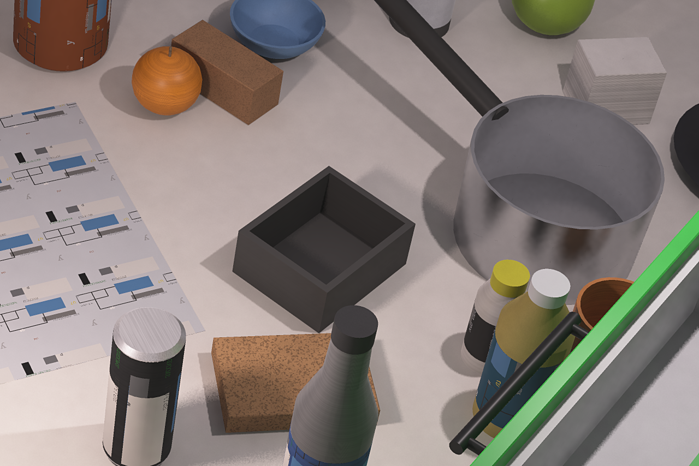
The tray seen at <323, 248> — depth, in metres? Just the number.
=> 1.7
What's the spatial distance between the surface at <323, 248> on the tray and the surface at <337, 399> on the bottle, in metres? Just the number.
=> 0.36
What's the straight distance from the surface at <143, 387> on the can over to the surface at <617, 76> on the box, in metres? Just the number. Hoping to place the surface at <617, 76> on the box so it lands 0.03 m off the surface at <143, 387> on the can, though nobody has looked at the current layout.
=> 0.62
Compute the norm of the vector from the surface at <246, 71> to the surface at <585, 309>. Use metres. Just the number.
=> 0.4
